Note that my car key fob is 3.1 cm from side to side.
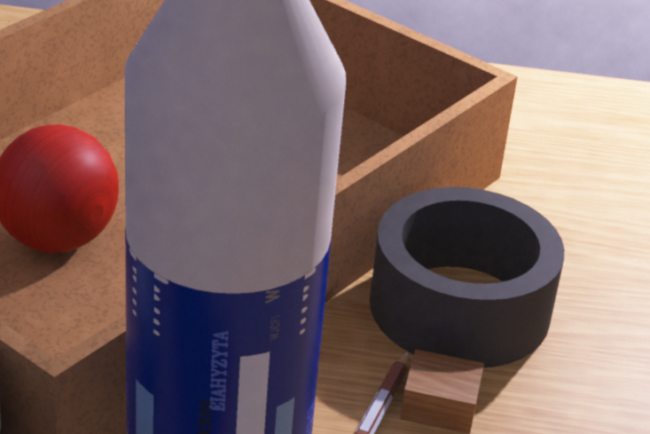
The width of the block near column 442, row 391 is 3.6 cm.
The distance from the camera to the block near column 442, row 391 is 76.5 cm.
